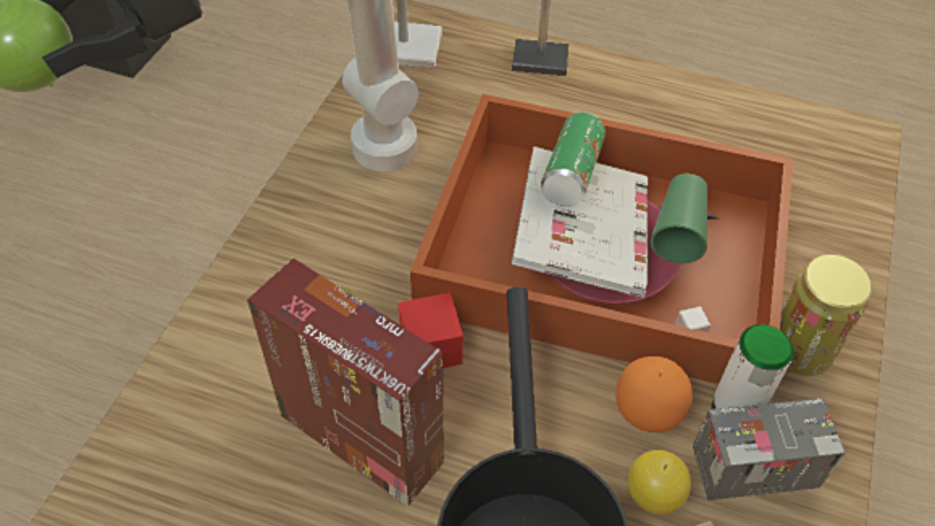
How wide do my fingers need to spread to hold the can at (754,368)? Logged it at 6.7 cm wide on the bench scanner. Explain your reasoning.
True size = 6.7 cm (given)
No estimate is needed, so the answer is 6.7 cm.
